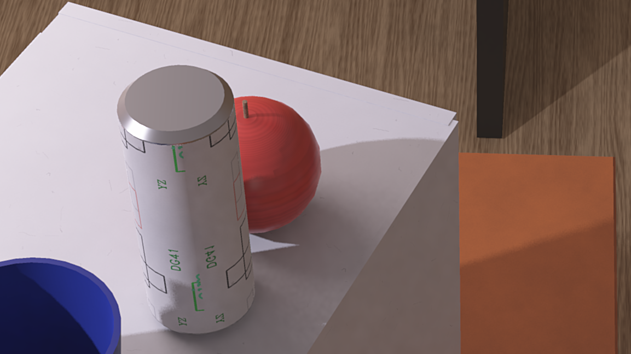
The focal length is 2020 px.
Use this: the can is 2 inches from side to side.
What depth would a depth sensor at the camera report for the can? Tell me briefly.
35.1 inches from the camera.
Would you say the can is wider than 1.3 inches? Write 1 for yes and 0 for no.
1
